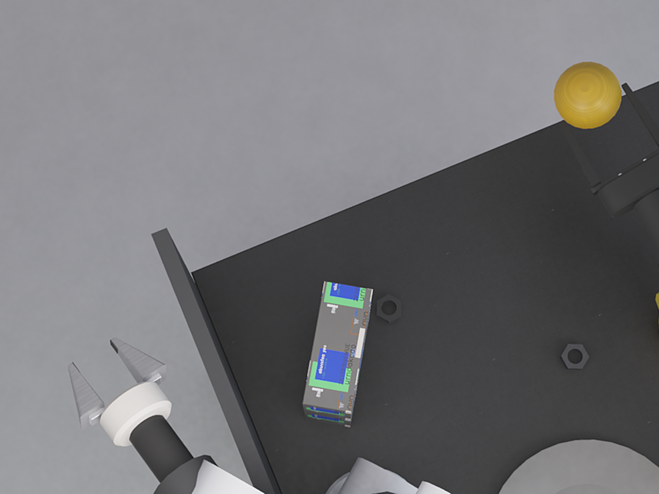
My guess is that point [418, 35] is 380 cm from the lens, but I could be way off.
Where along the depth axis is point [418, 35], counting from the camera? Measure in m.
3.17

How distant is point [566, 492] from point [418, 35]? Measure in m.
1.28

